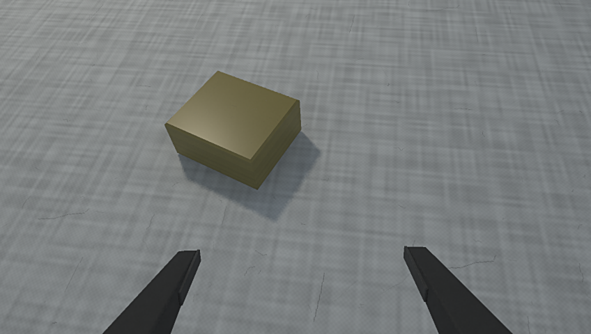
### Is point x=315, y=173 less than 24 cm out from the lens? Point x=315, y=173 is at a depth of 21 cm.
Yes.

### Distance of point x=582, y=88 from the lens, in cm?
24 cm.

